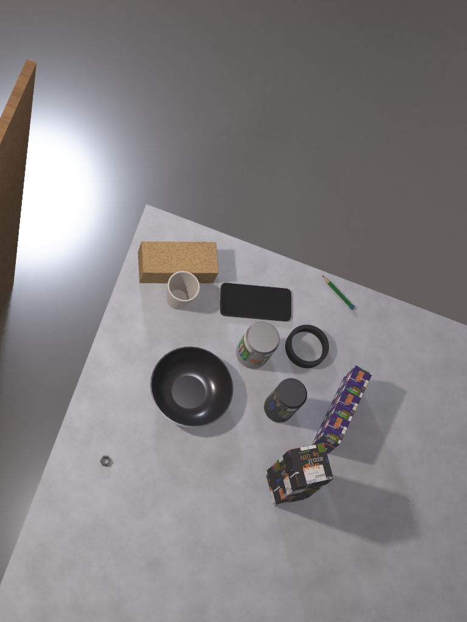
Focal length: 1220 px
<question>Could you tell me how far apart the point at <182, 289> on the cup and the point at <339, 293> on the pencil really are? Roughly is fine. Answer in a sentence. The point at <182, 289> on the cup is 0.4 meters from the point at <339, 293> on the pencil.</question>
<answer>It comes to 0.4 meters.</answer>
